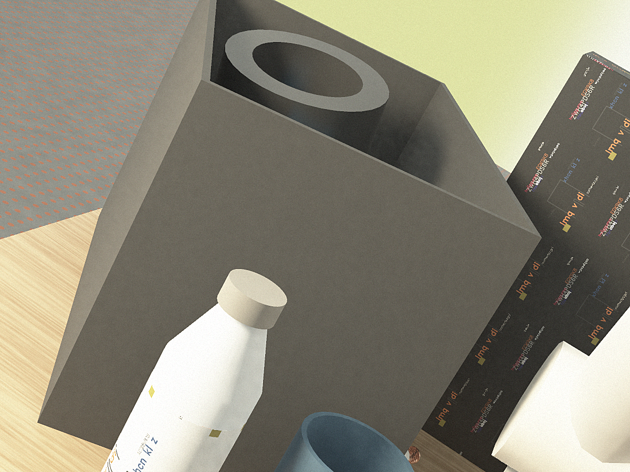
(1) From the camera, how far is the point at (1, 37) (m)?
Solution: I'd say 3.357 metres.
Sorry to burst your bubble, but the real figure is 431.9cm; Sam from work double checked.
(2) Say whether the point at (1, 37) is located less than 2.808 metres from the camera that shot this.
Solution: no
